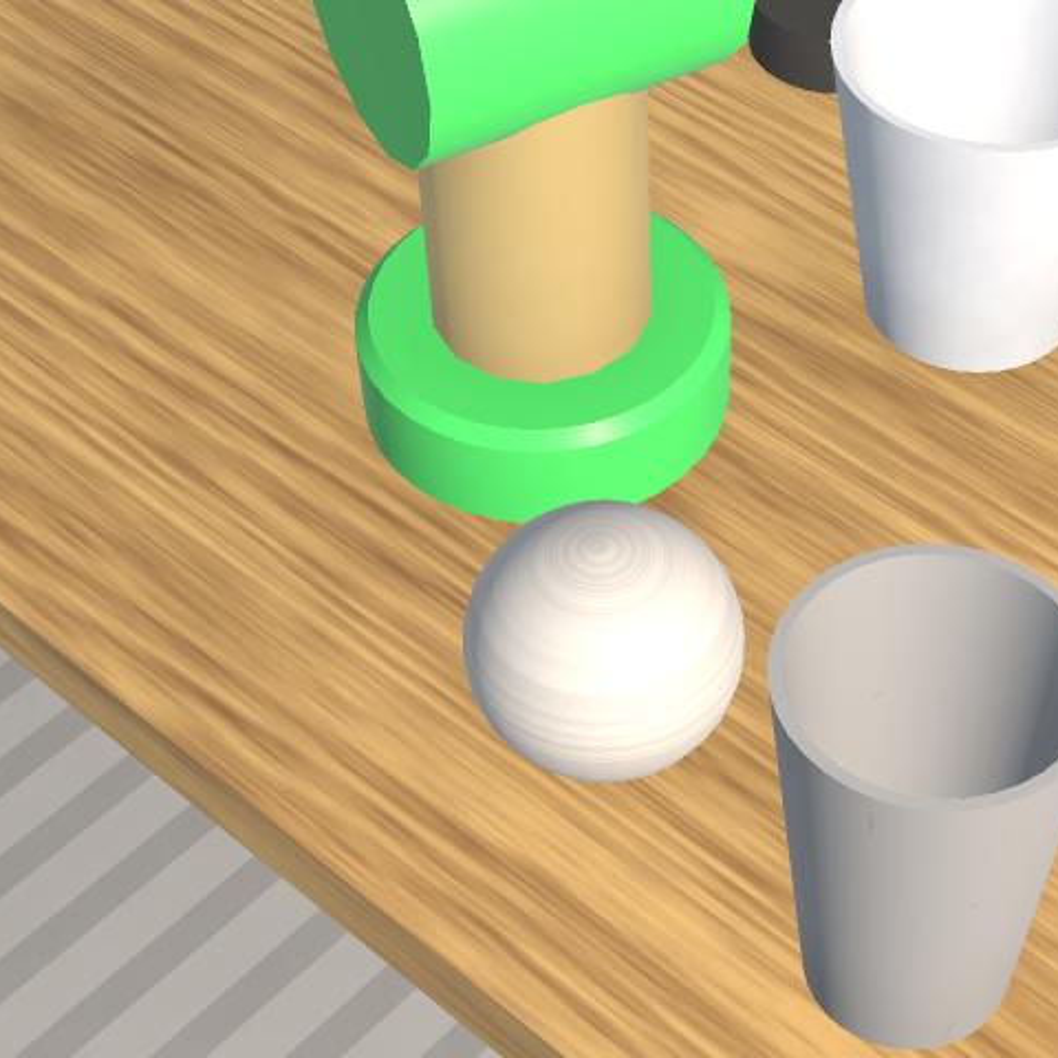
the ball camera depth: 599 millimetres
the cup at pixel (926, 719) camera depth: 587 millimetres
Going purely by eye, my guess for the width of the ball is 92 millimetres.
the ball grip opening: 65 millimetres
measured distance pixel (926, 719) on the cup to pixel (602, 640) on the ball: 74 millimetres
